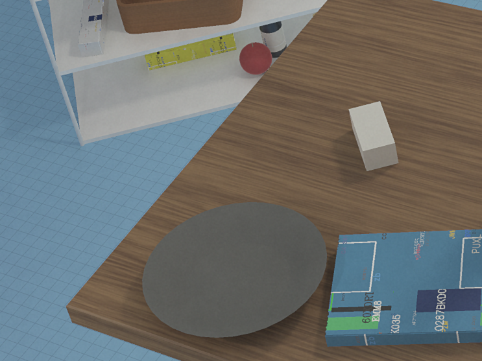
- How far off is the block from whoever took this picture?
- approximately 6.2 feet
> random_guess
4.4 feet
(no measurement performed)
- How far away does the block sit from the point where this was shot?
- approximately 6.2 feet
